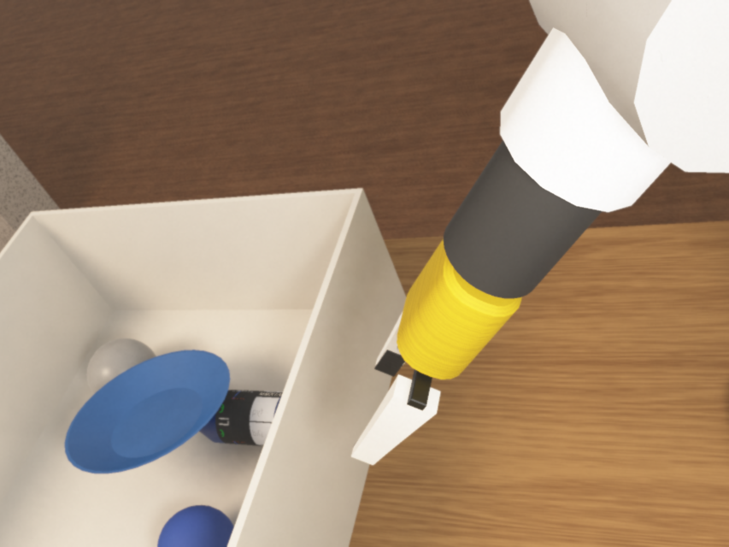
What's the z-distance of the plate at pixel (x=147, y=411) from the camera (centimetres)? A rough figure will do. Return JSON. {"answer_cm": 71}
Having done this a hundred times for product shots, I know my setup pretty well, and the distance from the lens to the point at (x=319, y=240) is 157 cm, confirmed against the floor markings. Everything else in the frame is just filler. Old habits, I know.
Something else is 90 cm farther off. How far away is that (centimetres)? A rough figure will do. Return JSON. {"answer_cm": 247}
